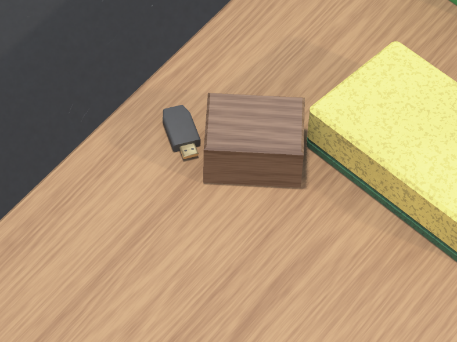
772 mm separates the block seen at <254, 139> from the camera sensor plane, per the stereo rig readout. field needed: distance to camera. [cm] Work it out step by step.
Distance from the camera ≈ 77.2 cm (as stated)
So the depth is 77.2 cm.
